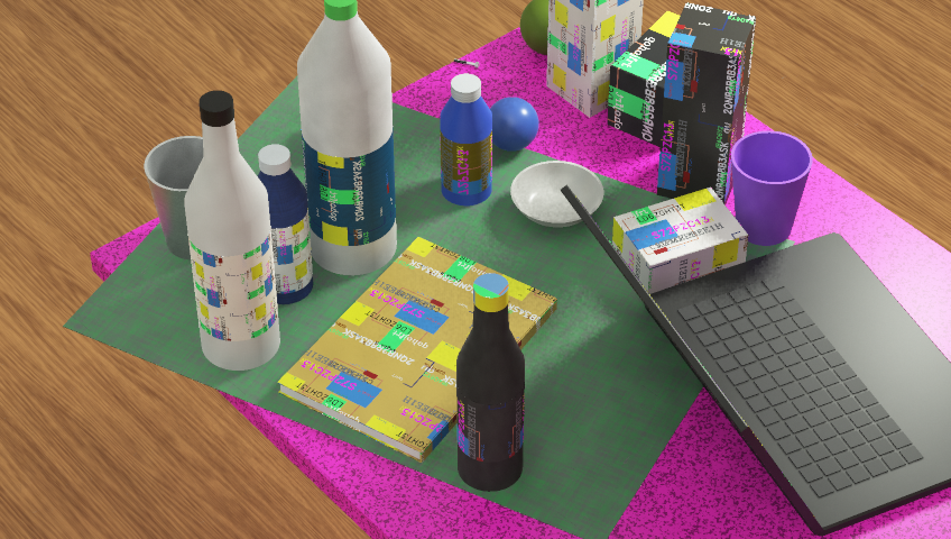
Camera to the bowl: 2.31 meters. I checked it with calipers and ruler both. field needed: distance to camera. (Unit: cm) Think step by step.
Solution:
Depth = 231.0 cm, as given
Answer: 231.0 cm
